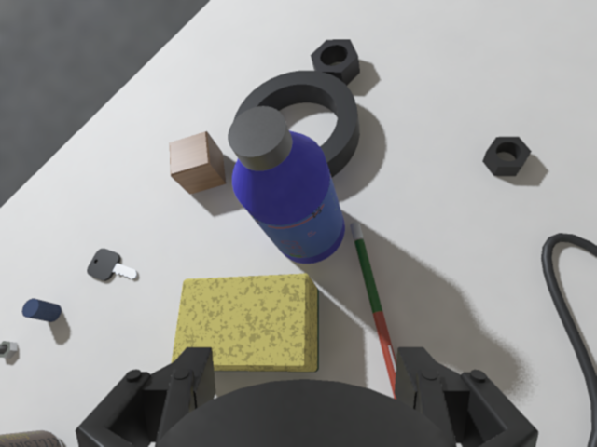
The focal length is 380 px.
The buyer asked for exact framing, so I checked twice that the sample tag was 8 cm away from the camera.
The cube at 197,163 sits 31 cm from the camera.
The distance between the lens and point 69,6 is 52 cm.
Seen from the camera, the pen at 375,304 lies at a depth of 26 cm.
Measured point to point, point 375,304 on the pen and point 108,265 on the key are 23 cm apart.
